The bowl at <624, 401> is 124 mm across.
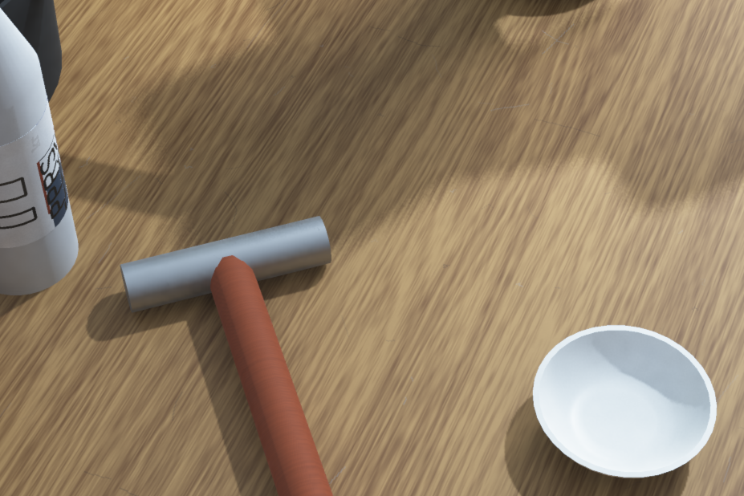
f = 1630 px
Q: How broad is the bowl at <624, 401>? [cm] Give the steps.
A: True span ≈ 12.4 cm (your figure)
Answer: 12.4 cm
